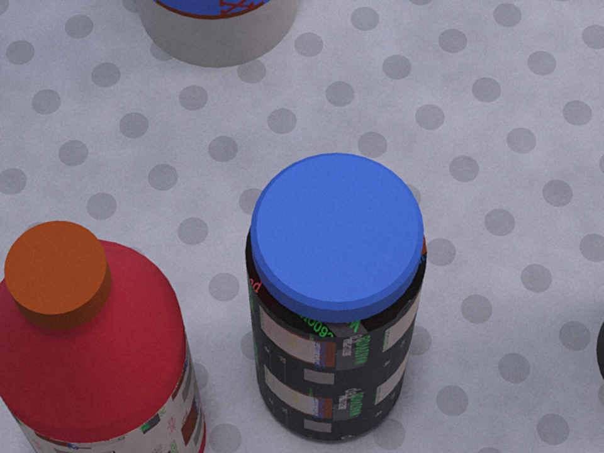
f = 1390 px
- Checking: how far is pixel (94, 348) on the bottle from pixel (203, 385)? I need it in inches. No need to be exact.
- about 6 inches
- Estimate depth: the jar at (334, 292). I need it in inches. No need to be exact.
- about 17 inches
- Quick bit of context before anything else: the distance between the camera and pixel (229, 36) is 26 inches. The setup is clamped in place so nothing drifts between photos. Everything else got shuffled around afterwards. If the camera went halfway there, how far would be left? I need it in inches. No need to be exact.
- 13 inches
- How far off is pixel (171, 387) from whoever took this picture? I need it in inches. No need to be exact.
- about 19 inches
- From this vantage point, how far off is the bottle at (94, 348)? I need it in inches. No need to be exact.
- about 18 inches
